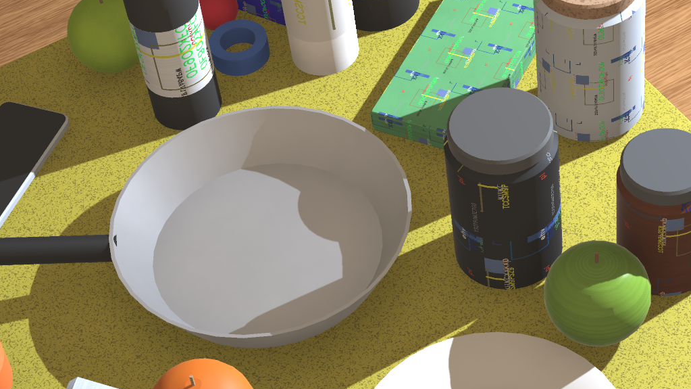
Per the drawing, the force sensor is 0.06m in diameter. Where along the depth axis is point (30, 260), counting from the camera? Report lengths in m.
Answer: Approximately 1.41 meters
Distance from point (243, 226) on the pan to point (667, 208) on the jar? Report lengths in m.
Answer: Approximately 0.36 meters
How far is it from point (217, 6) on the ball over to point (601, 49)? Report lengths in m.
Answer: Approximately 0.37 meters
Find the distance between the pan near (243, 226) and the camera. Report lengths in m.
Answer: Approximately 1.46 meters
